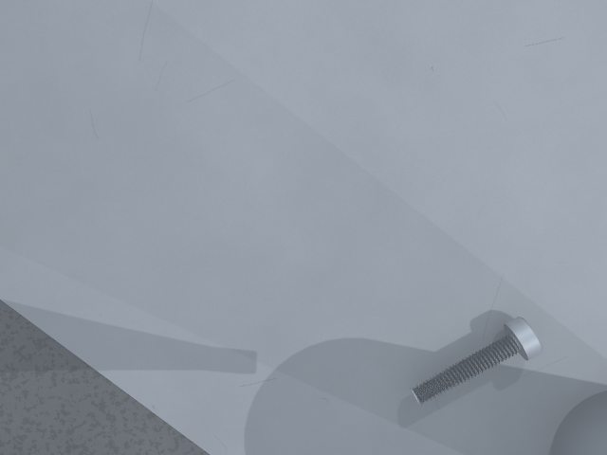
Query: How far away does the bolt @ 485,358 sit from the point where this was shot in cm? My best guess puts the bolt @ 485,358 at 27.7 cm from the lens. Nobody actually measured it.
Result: 20.3
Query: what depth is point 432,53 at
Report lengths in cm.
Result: 19.9
